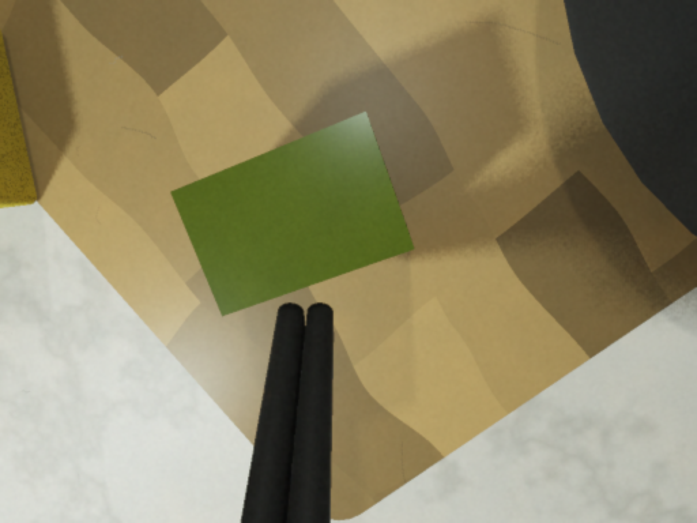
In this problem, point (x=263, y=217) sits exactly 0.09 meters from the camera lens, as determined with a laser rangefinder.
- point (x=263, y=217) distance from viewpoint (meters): 0.09
